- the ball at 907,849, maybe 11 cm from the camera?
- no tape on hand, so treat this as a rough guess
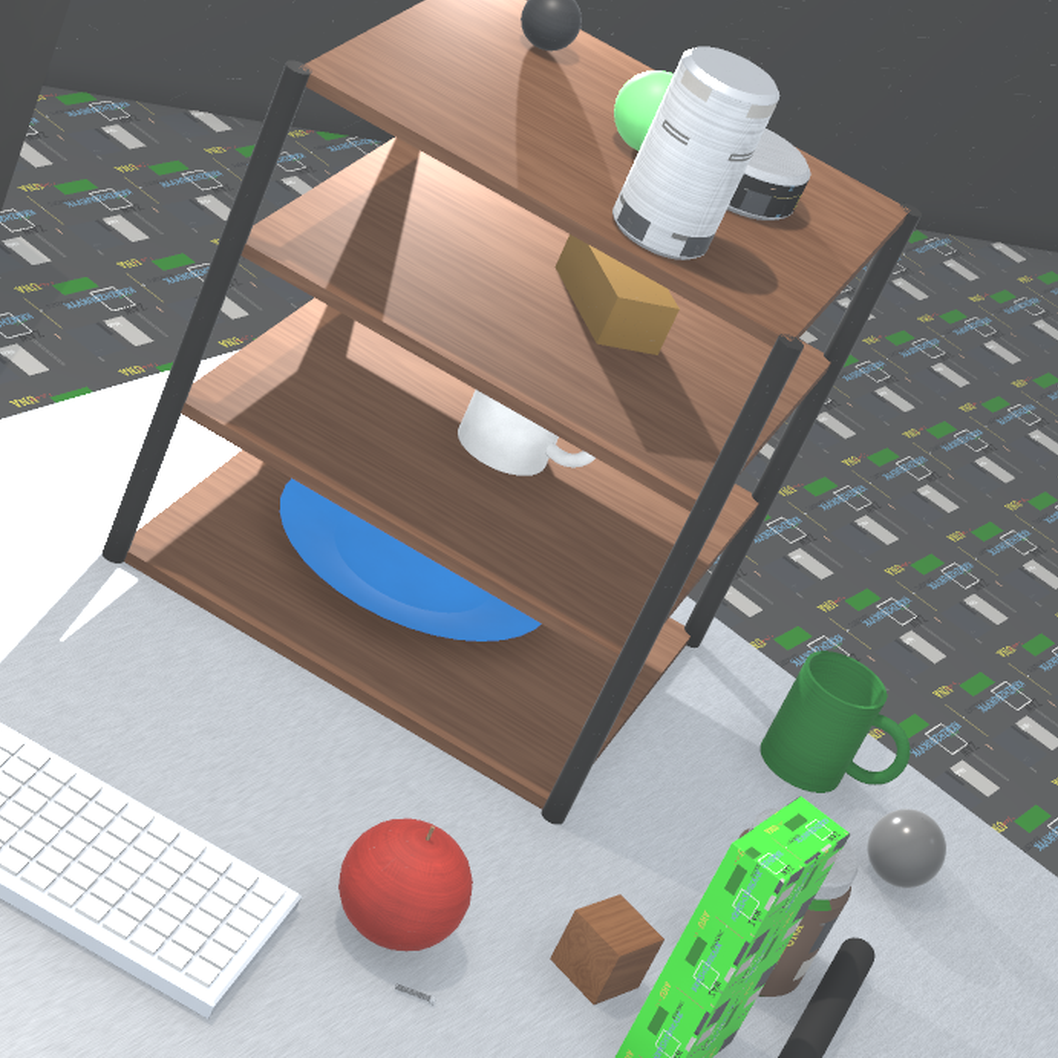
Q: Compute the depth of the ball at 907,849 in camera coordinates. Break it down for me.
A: Physical span ≈ 5.5 cm
Endpoints: (871, 865), (940, 831)
Span in pixels = √((940 − 871)² + (865 − 831)²) = 77 px
Focal length ≈ 2860 px
Depth = focal length × physical span ÷ span in pixels = 2860 × 5.5 ÷ 77 = 204.3 cm
